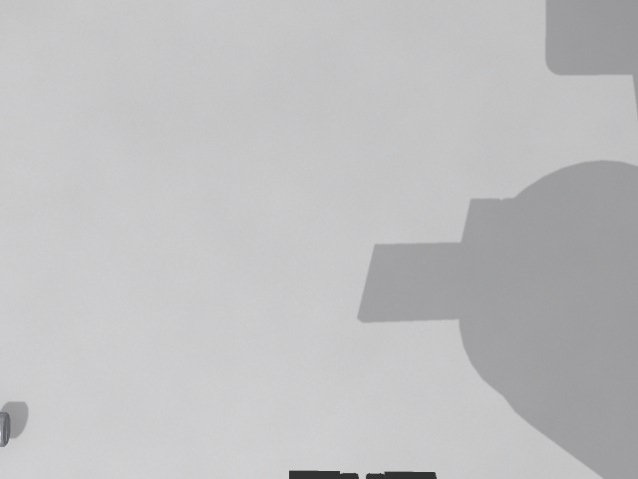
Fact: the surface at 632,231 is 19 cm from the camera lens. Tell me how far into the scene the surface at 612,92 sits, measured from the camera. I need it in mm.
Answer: Roughly 195 millimeters.
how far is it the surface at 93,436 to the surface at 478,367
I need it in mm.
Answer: Roughly 92 millimeters.
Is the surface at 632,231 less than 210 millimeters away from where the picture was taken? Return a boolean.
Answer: True
